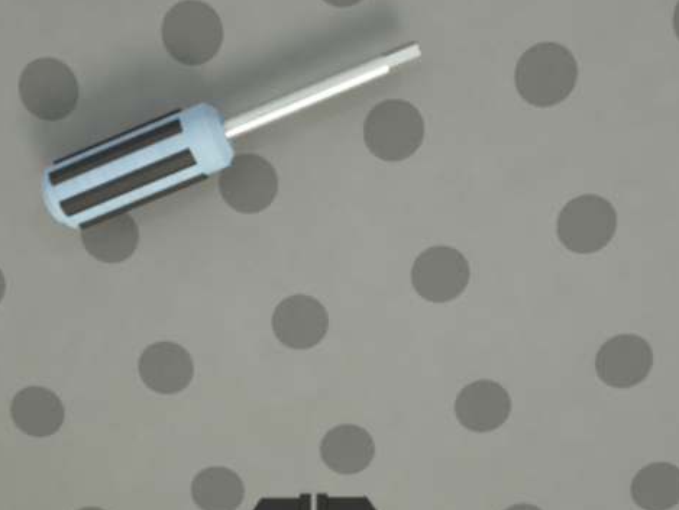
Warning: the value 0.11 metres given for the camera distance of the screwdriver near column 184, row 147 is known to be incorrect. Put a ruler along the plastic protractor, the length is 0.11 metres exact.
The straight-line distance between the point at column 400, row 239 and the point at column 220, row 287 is 0.058 metres.
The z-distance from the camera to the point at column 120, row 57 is 0.195 metres.
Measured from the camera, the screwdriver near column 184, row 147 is 0.181 metres away.
